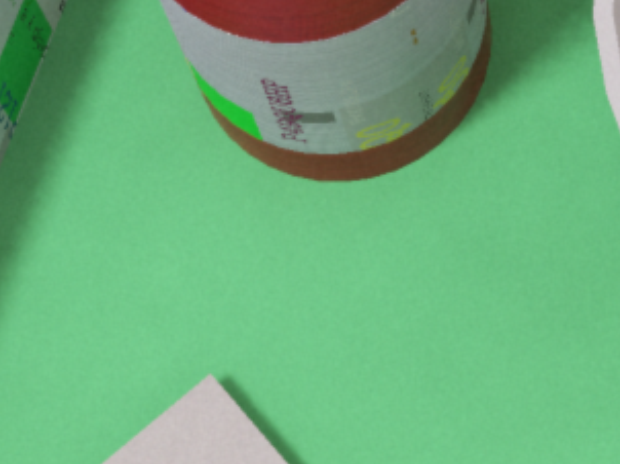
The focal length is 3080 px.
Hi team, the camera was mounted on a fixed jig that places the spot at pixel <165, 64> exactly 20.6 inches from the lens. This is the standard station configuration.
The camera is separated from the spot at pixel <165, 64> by 20.6 inches.
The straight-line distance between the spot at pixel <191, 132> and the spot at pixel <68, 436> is 2.2 inches.
